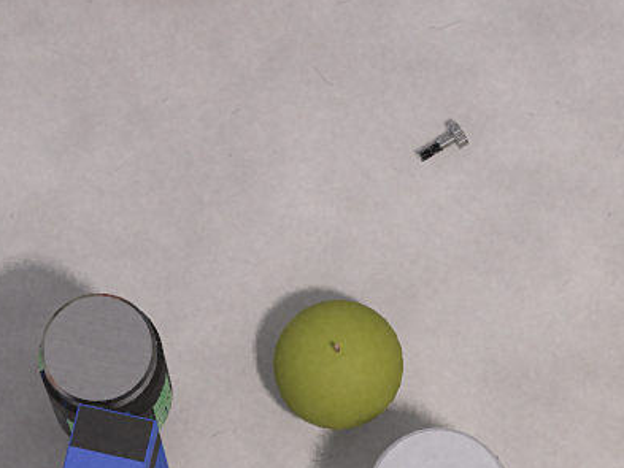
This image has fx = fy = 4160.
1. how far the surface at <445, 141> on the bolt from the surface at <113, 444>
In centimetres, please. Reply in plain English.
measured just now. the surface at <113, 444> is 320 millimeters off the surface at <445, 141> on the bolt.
Straight-line distance, the surface at <445, 141> on the bolt to the surface at <113, 444>: 32 cm.
